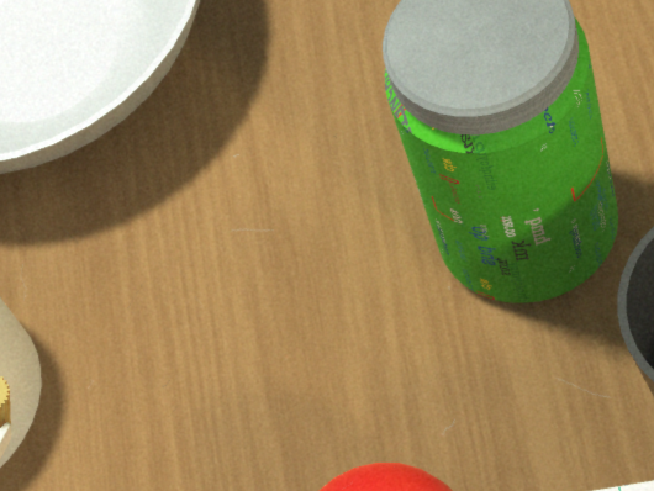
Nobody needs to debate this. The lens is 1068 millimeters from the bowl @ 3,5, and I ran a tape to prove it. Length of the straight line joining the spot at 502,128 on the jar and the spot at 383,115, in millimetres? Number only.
202
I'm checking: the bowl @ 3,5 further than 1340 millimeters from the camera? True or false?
False
